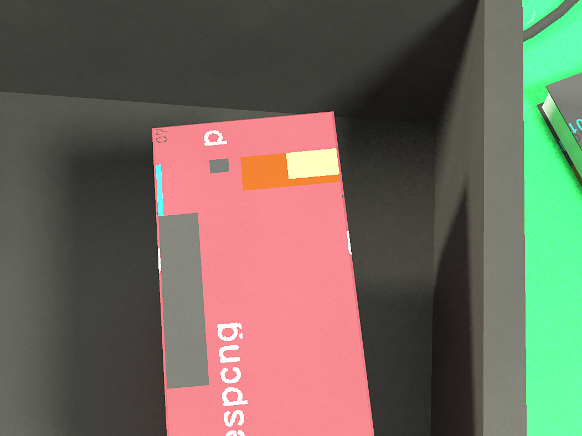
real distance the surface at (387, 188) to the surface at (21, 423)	185 mm
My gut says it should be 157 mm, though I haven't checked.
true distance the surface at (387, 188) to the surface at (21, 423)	185 mm
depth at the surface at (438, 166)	597 mm
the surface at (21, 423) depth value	554 mm
